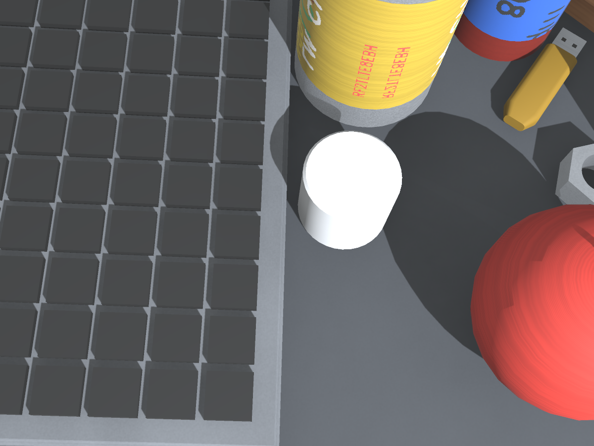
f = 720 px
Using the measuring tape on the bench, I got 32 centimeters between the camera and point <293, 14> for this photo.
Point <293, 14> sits 32 centimeters from the camera.
